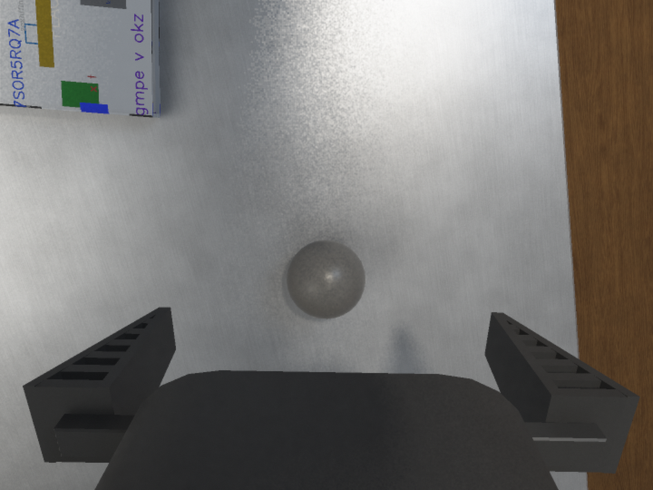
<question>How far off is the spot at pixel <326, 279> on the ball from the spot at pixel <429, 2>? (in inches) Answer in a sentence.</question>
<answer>The direct distance between the spot at pixel <326, 279> on the ball and the spot at pixel <429, 2> works out to 6 inches.</answer>
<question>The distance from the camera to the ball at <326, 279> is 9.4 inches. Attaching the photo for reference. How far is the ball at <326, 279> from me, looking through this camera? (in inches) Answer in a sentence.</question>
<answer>Along the camera's viewing axis, the ball at <326, 279> is 9.4 inches out.</answer>
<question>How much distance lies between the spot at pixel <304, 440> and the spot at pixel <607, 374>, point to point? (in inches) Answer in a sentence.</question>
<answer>In the real scene, the spot at pixel <304, 440> and the spot at pixel <607, 374> are separated by 55.5 inches, point to point.</answer>
